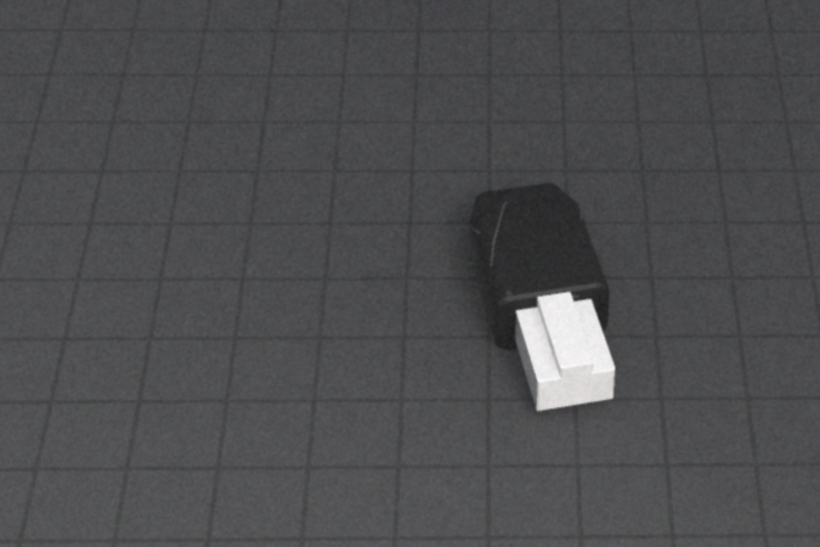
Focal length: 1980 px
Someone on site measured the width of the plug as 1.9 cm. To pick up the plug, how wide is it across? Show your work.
Real size = 1.9 cm (given)
So the width is 1.9 cm.
